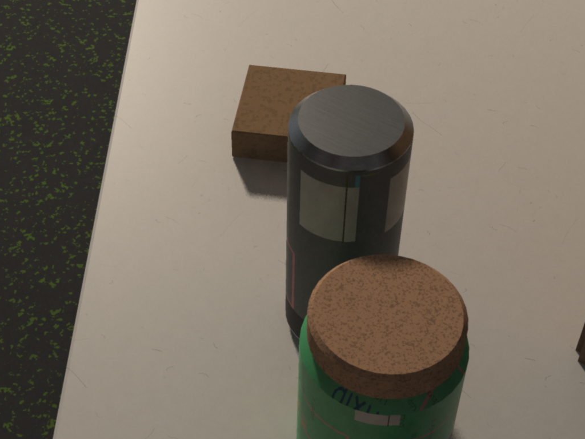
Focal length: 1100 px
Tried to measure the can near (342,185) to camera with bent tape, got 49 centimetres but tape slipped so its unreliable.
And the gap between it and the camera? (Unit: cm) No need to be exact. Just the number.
45

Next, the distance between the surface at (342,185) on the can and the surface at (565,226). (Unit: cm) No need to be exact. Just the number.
20

